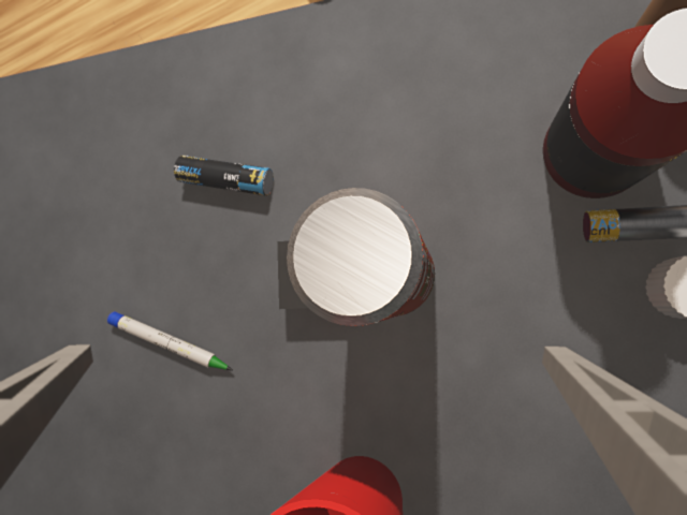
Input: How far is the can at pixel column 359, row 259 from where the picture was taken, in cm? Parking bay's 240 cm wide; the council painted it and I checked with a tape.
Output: about 18.8 cm
